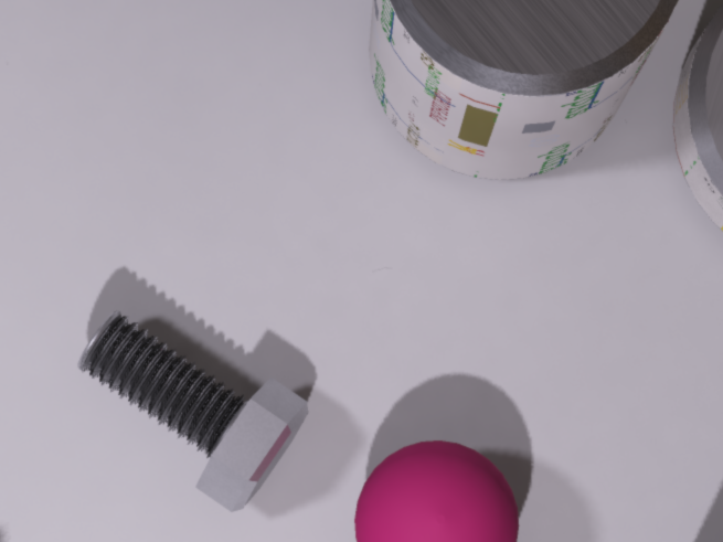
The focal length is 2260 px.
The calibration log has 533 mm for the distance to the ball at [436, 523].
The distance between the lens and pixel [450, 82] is 499 mm.
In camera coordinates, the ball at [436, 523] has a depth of 533 mm.
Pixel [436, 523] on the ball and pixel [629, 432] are 70 mm apart.
